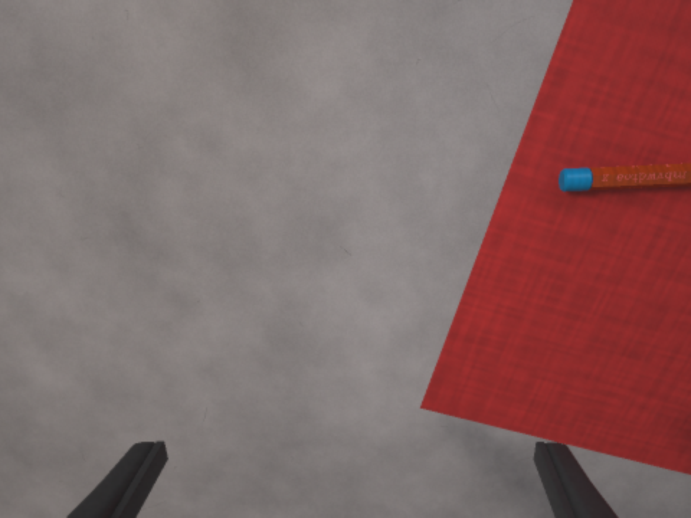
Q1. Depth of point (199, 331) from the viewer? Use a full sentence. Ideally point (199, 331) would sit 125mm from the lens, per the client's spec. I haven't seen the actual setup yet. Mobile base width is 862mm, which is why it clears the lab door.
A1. Point (199, 331) is at a depth of 276mm.

